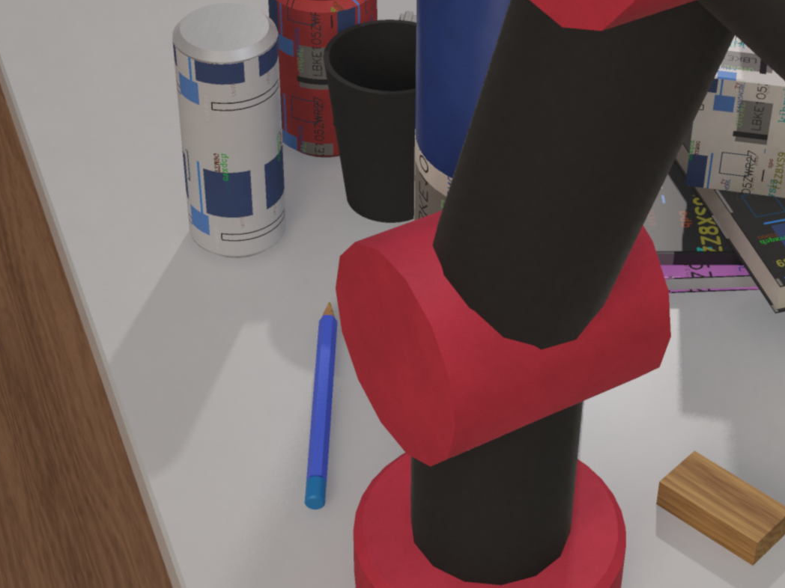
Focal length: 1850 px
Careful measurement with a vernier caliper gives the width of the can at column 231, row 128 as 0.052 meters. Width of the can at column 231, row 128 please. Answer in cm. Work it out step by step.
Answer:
True span = 5.2 cm (your figure)
There's nothing to calculate: the width is 5.2 cm.
